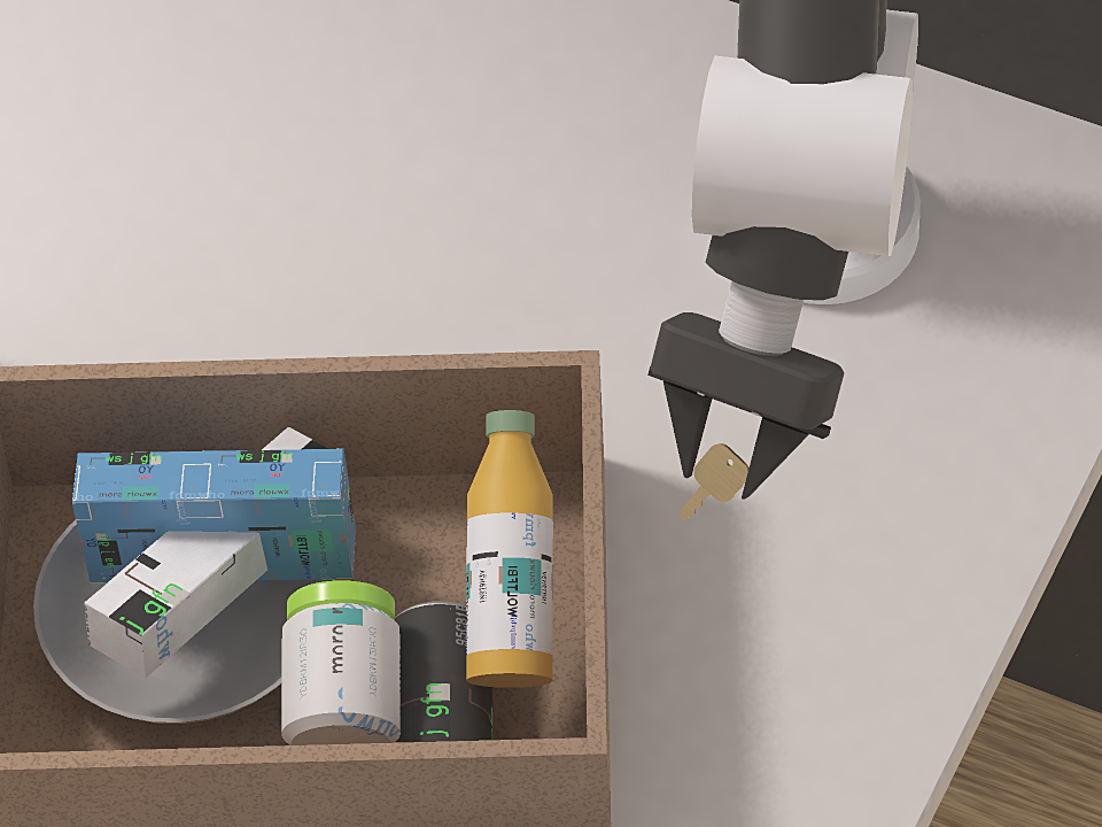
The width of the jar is 0.07 m.
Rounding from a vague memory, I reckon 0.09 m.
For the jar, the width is 0.07 m.
